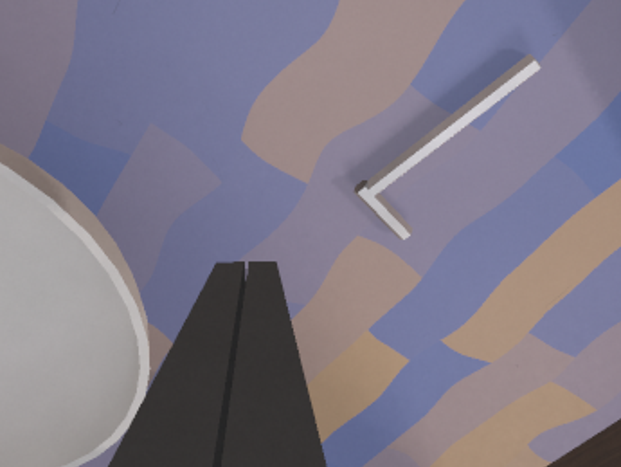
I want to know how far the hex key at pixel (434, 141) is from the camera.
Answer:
The depth is 15.5cm.
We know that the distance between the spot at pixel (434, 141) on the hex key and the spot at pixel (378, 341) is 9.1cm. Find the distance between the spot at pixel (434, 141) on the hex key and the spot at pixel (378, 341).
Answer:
It comes to 9.1cm.
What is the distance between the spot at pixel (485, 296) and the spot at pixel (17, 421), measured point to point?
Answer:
It comes to 19.1cm.
